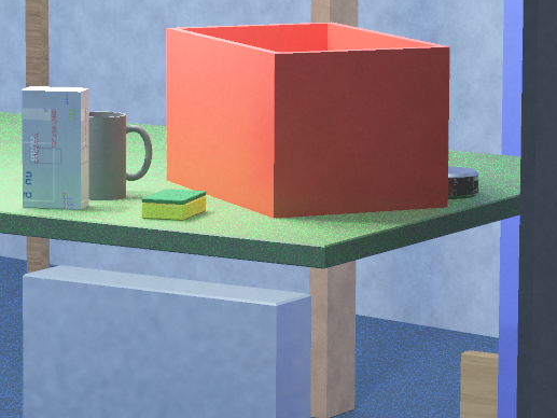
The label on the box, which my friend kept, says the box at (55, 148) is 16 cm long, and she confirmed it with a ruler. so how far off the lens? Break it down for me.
Actual span = 16.0 cm (as stated)
Edge pixels: (54, 87), (56, 208)
Apparent span = sqrt((56 - 54)^2 + (208 - 87)^2) = 121 px
Focal length: about 3160 px
Depth = focal length * actual span / apparent span = 3160 * 16.0 / 121 = 417.9 cm
